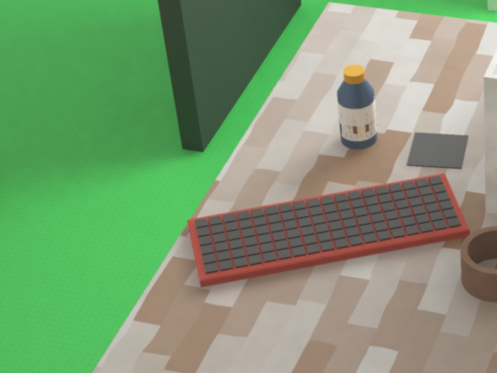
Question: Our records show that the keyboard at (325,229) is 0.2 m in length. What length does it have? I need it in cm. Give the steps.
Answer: True span = 20.0 cm, as given
No estimate is needed, so the answer is 20.0 cm.
